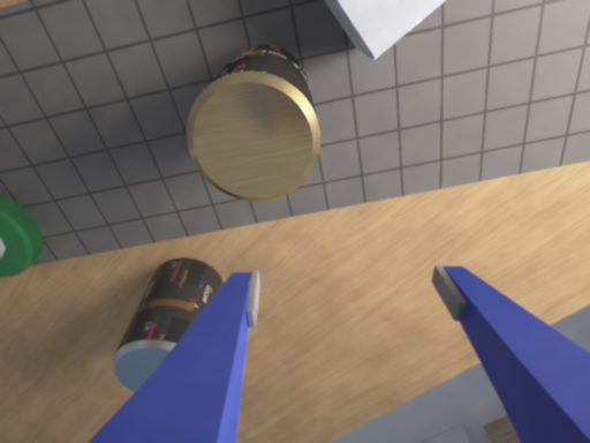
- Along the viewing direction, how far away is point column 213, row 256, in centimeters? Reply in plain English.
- 36 centimeters.
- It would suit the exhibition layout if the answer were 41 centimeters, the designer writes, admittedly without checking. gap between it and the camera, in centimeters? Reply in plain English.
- Its depth is about 36 centimeters.
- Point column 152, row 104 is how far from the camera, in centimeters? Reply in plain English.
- I'd estimate 28 centimeters.
